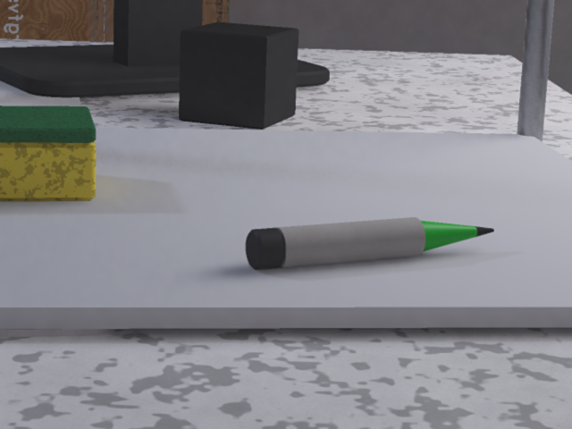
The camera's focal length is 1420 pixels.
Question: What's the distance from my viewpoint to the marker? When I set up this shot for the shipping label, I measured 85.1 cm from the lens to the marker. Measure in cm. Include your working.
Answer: Depth ≈ 85.1 cm, as given
So the depth is 85.1 cm.
